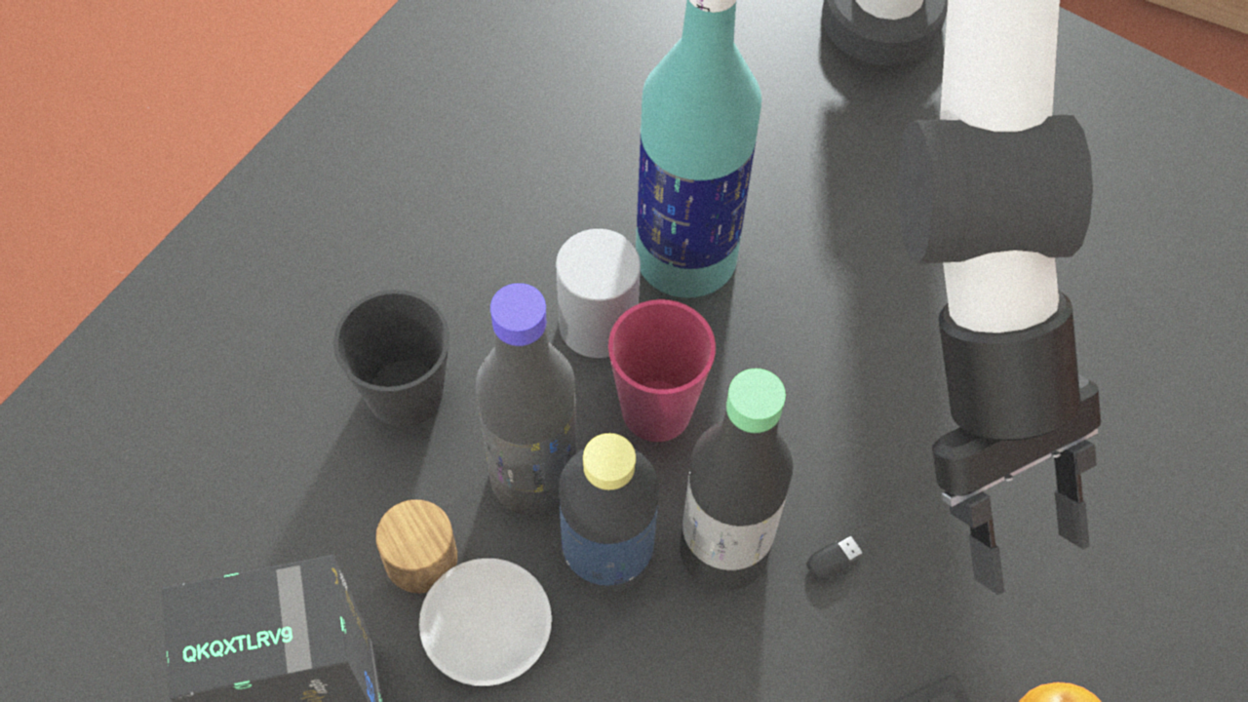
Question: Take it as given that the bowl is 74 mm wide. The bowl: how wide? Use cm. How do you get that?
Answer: Real span = 7.4 cm (as stated)
There's nothing to calculate: the width is 7.4 cm.
